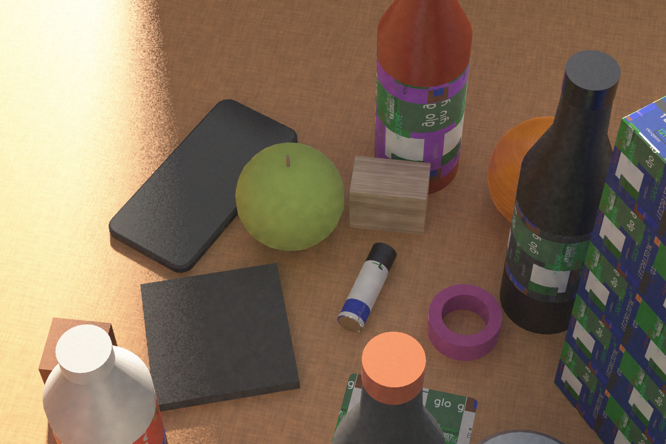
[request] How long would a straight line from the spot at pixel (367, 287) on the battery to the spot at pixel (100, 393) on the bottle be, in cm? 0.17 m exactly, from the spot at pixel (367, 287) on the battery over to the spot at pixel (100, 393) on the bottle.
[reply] 17cm
